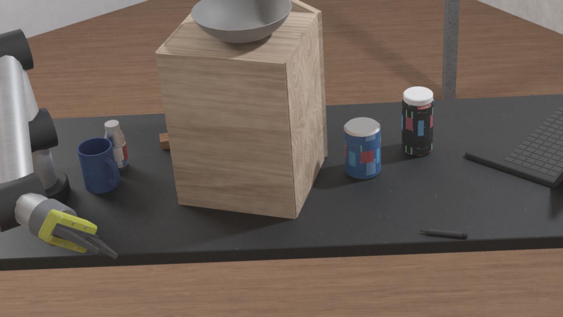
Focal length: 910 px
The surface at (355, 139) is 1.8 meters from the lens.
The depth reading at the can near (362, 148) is 1.8 meters.
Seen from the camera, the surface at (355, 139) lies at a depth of 1.8 meters.
